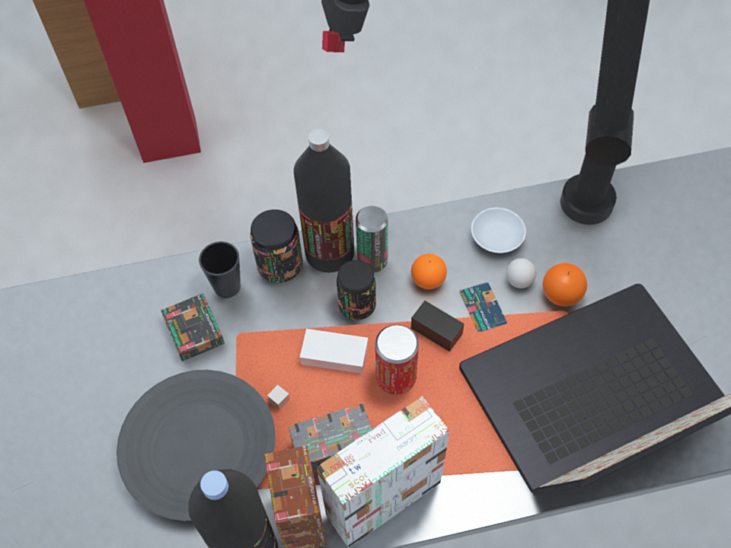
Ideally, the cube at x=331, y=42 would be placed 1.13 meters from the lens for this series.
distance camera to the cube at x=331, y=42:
1.39 meters
